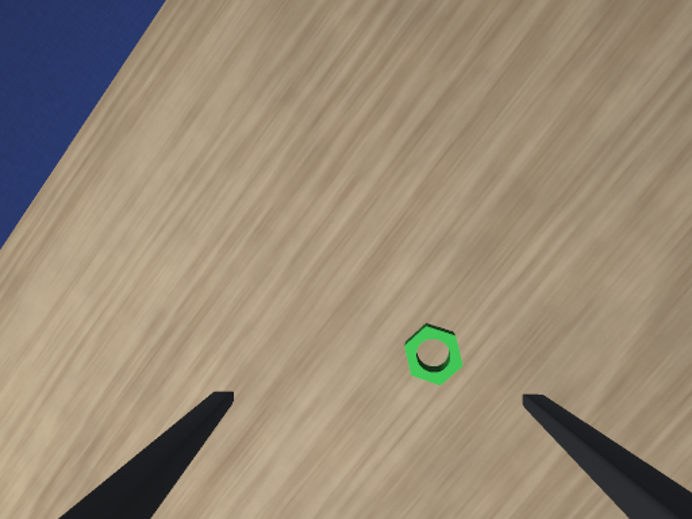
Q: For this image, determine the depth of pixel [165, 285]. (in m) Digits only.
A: 0.369
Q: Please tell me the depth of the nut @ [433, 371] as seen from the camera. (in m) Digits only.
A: 0.308
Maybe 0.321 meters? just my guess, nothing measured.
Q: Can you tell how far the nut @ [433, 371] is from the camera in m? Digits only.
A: 0.308
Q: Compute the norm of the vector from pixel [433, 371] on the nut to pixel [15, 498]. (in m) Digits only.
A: 0.416
